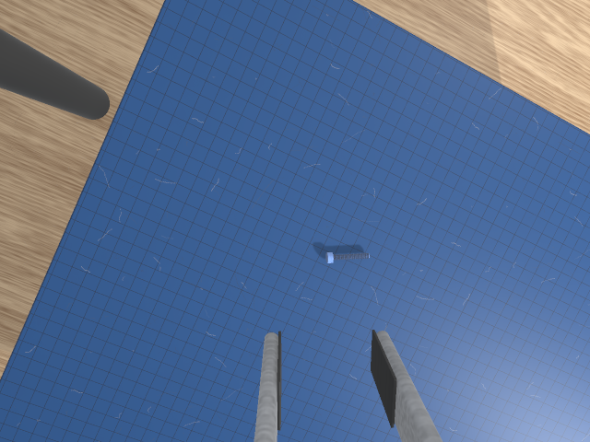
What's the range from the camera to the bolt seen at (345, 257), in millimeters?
Approximately 409mm
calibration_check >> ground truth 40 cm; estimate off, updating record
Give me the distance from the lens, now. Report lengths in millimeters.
400mm
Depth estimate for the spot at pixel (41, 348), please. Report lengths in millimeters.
Approximately 383mm
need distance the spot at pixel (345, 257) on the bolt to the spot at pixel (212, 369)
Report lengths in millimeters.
Approximately 180mm
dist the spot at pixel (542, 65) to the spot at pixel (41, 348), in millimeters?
Approximately 1367mm
